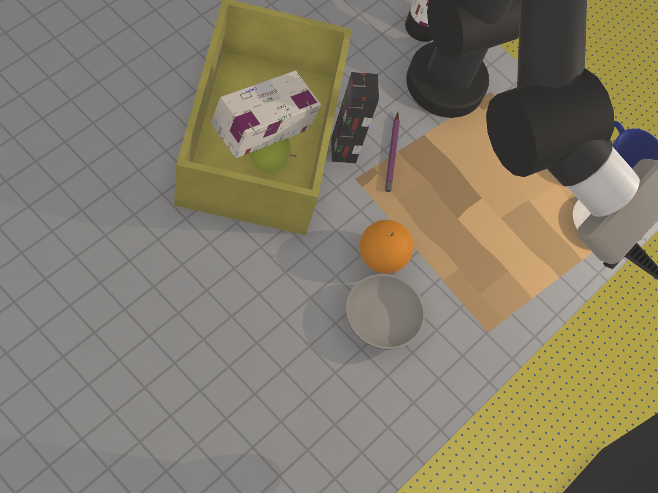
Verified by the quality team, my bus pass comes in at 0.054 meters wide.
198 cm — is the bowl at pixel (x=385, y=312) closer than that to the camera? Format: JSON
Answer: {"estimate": true}
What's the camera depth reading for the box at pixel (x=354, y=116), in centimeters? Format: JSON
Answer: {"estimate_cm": 148.7}
